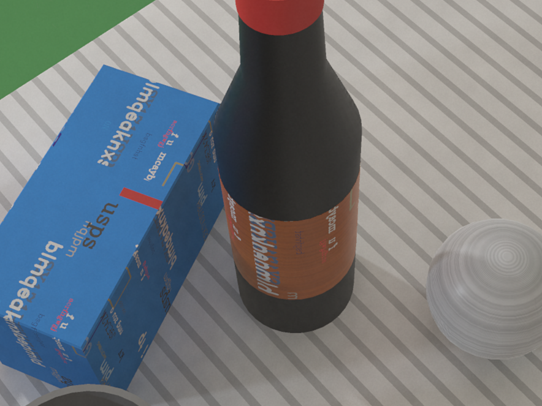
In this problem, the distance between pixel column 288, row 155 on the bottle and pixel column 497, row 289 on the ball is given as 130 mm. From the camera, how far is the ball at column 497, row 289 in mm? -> roughly 457 mm
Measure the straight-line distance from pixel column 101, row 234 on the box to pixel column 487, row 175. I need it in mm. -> roughly 221 mm
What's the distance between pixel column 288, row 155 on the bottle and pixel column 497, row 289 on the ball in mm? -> 130 mm
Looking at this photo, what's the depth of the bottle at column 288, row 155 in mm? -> roughly 388 mm
